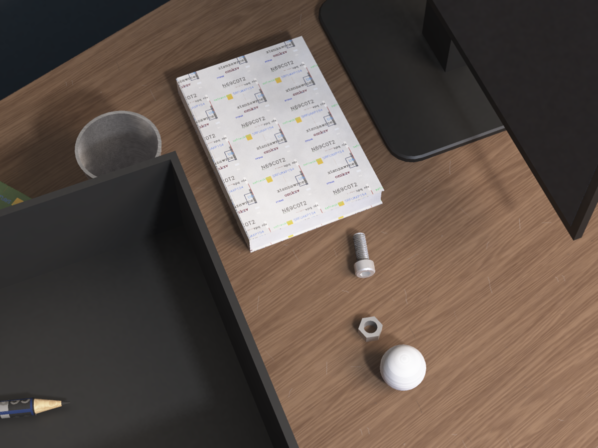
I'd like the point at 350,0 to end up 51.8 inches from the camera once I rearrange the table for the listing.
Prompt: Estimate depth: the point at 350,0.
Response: 46.4 inches

